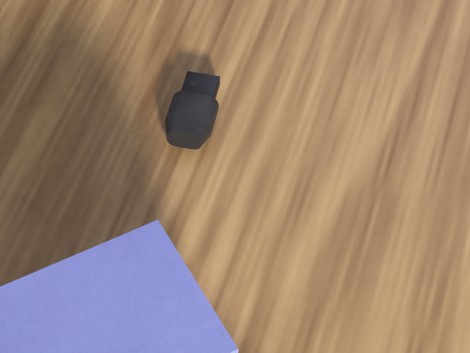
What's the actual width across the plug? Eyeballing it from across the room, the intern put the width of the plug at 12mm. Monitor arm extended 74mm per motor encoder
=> Probably around 17mm.
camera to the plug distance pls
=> 449mm or so.
